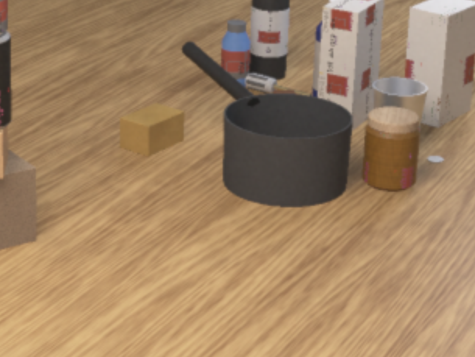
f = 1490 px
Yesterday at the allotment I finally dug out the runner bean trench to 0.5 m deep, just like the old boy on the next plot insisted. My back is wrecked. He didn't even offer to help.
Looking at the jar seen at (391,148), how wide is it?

About 0.07 m.

